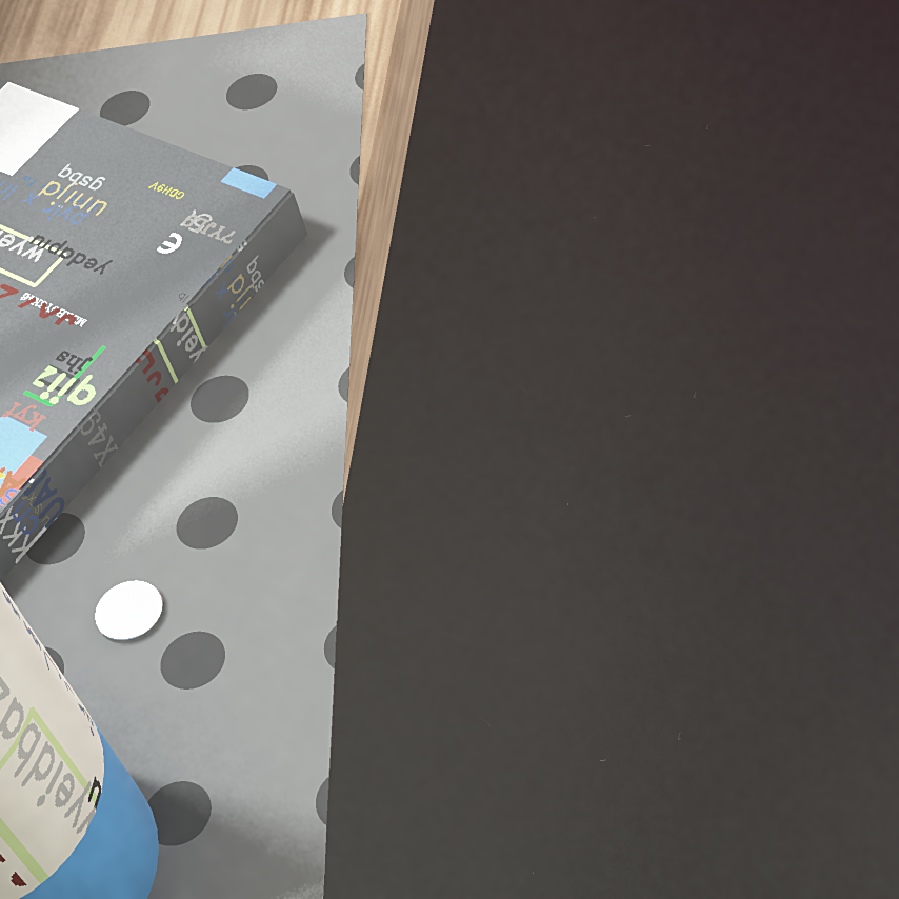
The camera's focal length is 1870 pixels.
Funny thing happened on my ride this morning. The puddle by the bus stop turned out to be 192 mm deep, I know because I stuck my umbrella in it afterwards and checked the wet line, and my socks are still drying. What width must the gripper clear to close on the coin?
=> 18 mm.
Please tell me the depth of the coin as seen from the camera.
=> 481 mm.
